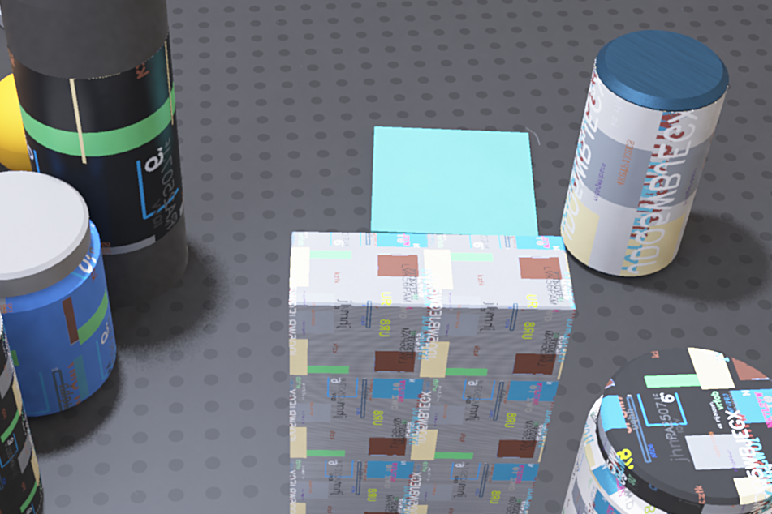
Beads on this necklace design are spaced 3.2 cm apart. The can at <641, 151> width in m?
0.064

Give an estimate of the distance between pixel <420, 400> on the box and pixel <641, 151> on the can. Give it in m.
0.232

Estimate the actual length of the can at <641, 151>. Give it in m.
0.132

